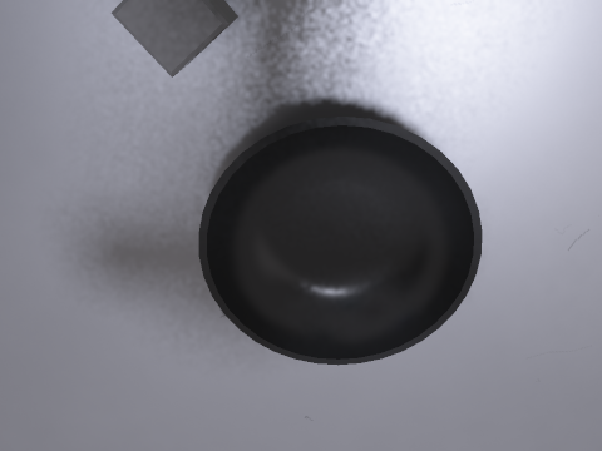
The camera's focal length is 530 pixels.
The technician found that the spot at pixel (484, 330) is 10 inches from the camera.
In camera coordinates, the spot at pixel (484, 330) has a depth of 10 inches.
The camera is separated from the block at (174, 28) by 7 inches.
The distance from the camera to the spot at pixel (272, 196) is 9 inches.
